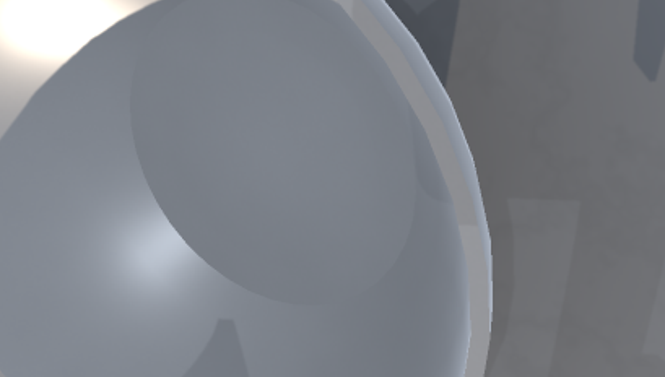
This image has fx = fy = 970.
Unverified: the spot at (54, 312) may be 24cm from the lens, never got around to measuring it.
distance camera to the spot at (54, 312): 21.4cm.
